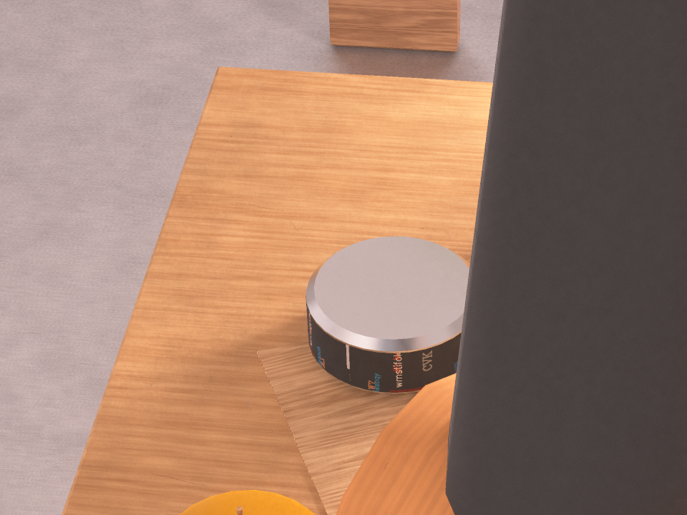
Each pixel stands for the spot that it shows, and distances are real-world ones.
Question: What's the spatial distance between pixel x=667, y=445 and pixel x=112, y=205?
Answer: around 162.7 cm

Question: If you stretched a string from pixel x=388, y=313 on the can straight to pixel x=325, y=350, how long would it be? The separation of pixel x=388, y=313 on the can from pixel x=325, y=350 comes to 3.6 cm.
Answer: 3.6 cm

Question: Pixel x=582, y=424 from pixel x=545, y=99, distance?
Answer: around 9.8 cm

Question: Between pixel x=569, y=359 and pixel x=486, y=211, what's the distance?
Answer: around 4.8 cm

